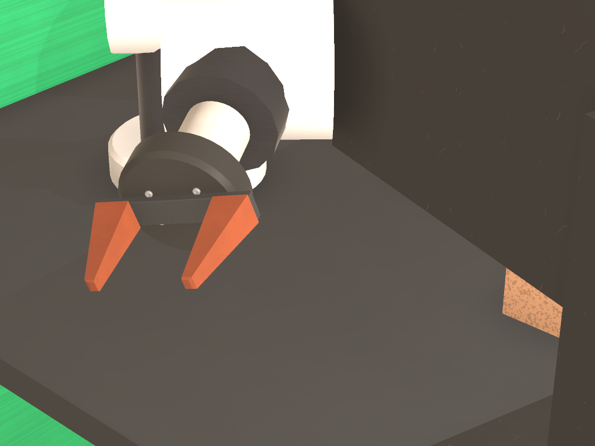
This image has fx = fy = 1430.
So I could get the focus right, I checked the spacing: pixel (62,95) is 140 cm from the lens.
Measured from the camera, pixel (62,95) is 140 cm away.
